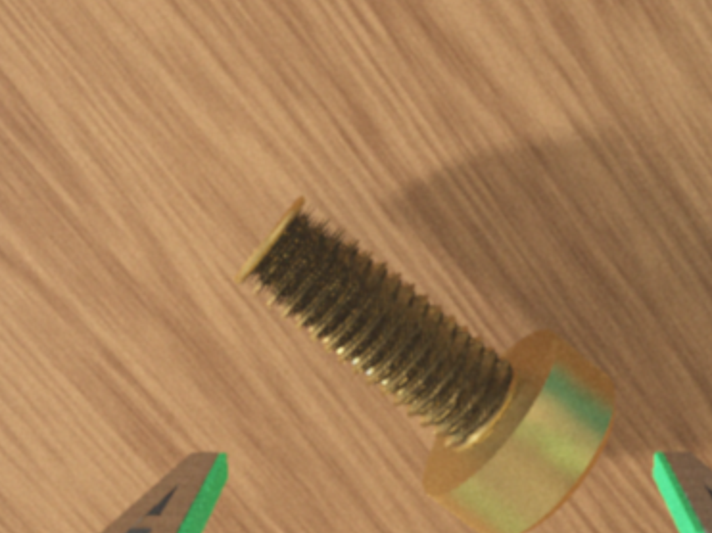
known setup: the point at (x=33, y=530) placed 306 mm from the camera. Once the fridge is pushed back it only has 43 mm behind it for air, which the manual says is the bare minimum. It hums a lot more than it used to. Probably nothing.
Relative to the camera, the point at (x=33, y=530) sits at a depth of 306 mm.
